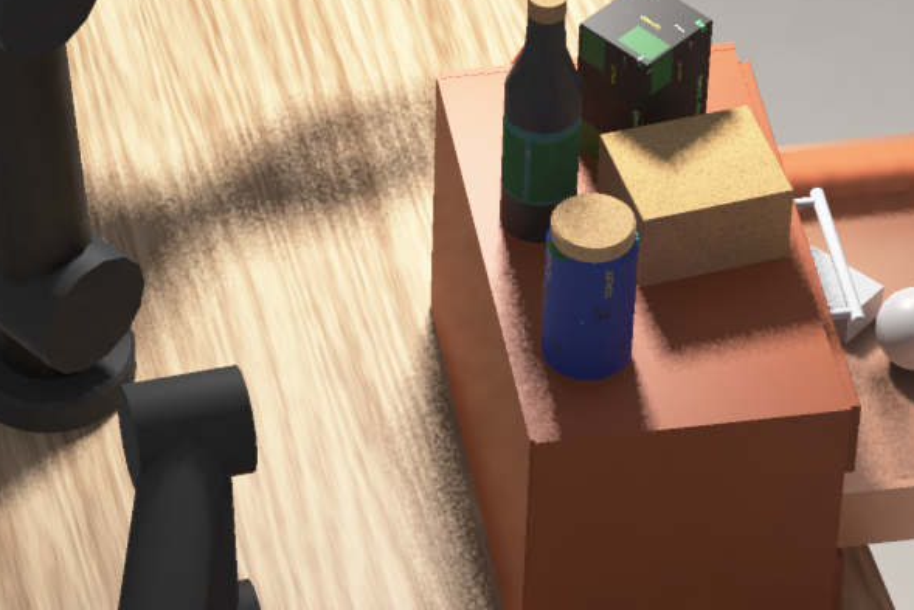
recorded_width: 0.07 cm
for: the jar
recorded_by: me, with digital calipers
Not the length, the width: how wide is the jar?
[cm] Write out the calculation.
0.07 cm can't be right, so I'll go by the picture.
Distance from the camera ≈ 396.4 cm
Endpoints: (545, 283), (635, 289)
Size in pixels = √((635 - 545)² + (289 - 283)²) = 90 px
Focal length ≈ 5300 px
True size = distance from the camera · size in pixels / focal length = 396.4 · 90 / 5300 = 6.7 cm
